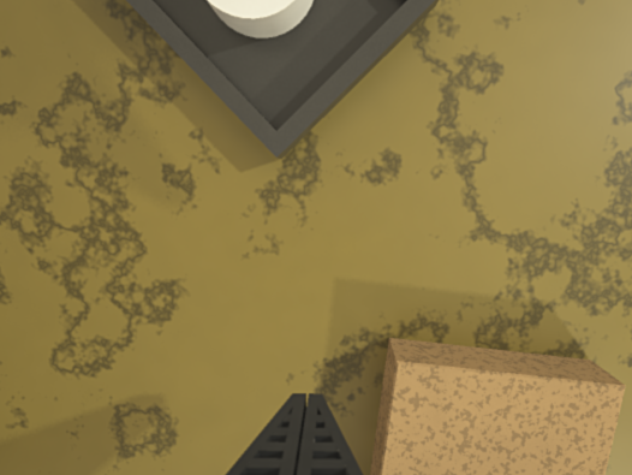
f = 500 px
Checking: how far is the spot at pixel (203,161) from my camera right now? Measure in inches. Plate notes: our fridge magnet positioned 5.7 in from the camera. 8.2
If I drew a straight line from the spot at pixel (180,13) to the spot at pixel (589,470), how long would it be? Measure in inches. 9.4
